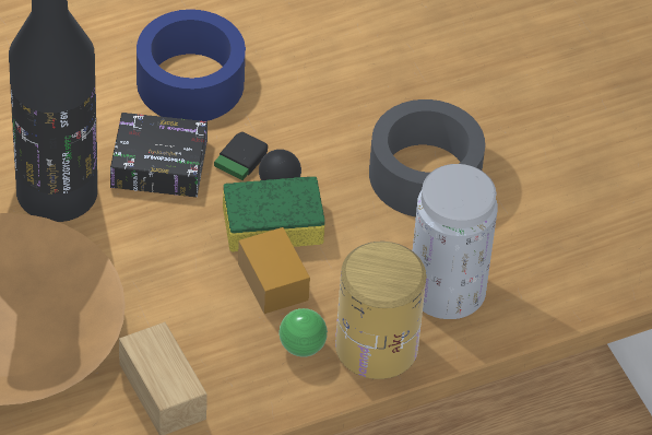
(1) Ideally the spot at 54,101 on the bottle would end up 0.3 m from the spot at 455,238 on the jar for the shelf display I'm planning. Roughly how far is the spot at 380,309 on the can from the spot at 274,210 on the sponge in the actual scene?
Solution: about 0.2 m
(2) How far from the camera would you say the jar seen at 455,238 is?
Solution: about 2.52 m
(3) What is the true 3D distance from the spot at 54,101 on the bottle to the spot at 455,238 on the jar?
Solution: about 0.37 m
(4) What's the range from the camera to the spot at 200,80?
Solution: about 2.72 m
